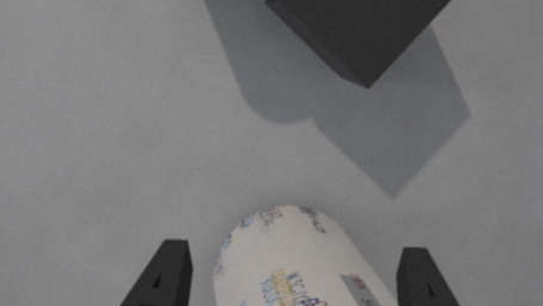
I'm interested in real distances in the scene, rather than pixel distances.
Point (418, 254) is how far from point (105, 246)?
~144 millimetres
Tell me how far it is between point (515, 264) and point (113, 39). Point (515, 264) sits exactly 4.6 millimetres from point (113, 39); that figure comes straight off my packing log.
About 177 millimetres, going by the photo. Is 4.6 millimetres a typo?
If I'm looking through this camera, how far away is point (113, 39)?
~211 millimetres
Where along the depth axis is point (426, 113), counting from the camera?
~232 millimetres
